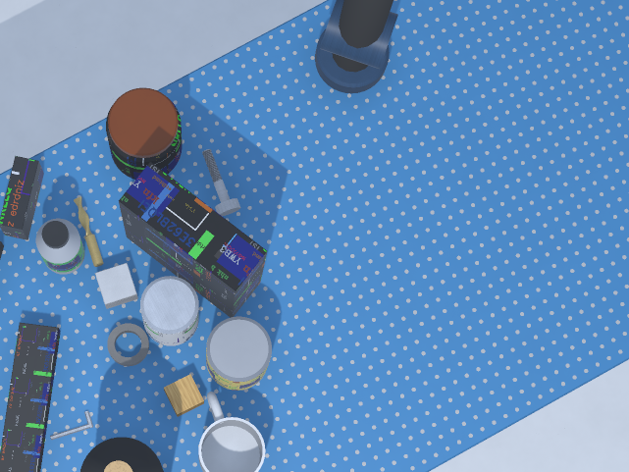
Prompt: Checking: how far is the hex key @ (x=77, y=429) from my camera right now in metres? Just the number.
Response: 2.08

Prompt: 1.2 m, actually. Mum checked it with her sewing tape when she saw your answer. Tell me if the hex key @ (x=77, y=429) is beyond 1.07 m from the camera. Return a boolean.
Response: True

